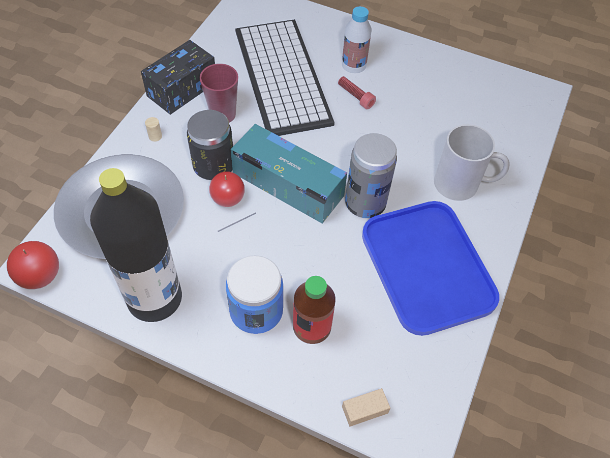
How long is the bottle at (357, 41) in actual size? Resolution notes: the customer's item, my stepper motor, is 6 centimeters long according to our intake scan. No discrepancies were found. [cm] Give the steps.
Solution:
Depth ≈ 127.4 cm
Endpoints: (353, 73), (360, 7)
Size in the image = √((360 − 353)² + (73 − 7)²) = 66 px
Focal length ≈ 650 px
Actual size = depth × size in the image ÷ focal length = 127.4 × 66 ÷ 650 = 12.9 cm
